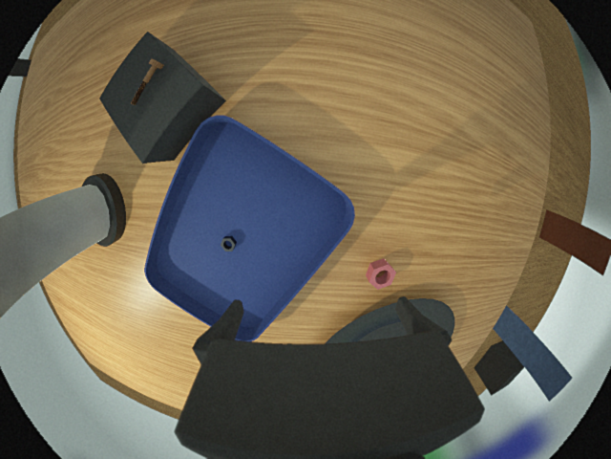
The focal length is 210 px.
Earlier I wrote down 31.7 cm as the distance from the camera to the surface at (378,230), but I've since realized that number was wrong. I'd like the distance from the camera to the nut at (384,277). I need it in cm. 20.2 cm.
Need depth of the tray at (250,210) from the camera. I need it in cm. 17.9 cm.
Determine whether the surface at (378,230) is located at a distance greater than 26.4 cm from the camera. No.
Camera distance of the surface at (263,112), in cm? 15.4 cm.
